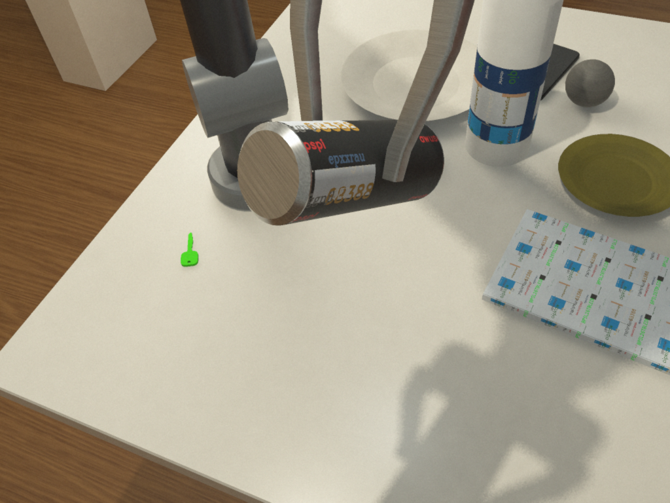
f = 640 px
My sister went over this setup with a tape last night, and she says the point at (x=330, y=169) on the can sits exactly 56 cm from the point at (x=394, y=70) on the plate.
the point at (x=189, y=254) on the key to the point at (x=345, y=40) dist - 37.9 cm
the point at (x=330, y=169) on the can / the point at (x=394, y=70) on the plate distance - 56 cm
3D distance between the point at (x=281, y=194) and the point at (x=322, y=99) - 52.6 cm
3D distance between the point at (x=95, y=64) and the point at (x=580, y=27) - 125.1 cm
